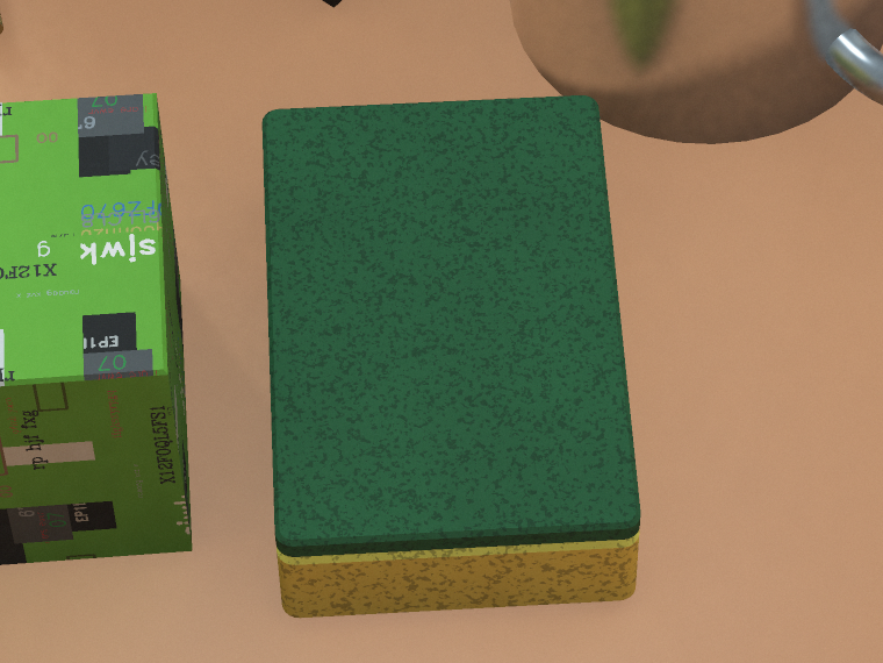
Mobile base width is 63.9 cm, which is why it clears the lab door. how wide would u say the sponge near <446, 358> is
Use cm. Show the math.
Depth ≈ 69.9 cm
Edge pixels: (270, 364), (623, 348)
Apparent span = √((623 − 270)² + (364 − 348)²) = 353 px
Focal length ≈ 3350 px
Physical span = depth × apparent span ÷ focal length = 69.9 × 353 ÷ 3350 = 7.4 cm
